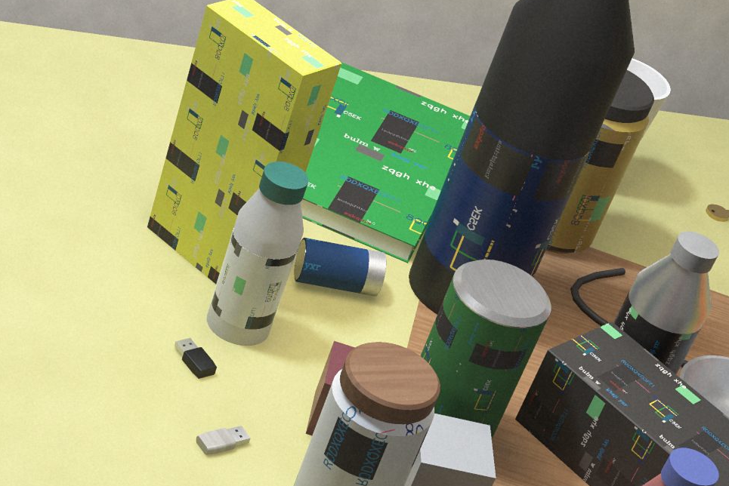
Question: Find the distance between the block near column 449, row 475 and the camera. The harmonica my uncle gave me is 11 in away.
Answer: The range from the camera to the block near column 449, row 475 is 39 in.

